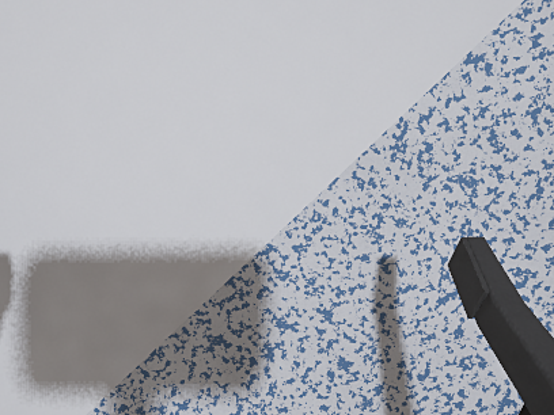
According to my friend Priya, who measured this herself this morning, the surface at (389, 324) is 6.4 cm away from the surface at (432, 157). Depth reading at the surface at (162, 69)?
19 cm.

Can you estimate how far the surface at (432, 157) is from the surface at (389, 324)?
6.4 cm.

